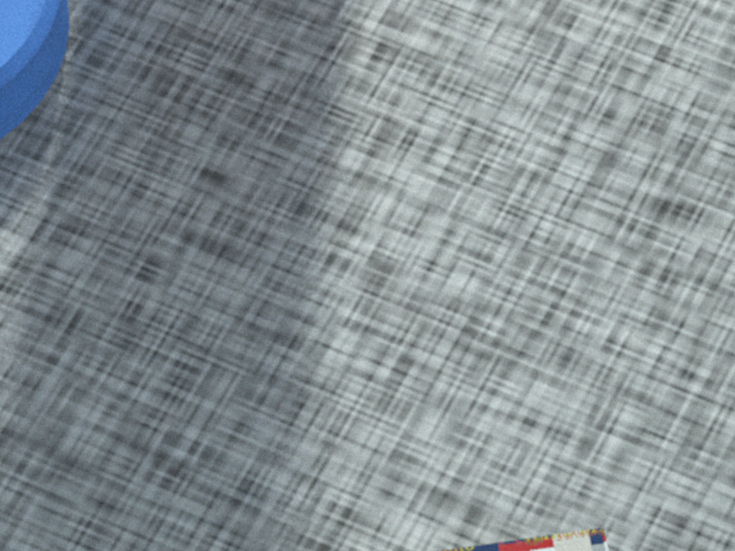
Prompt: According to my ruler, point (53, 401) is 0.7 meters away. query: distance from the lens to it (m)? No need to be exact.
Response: The depth is 0.7 meters.

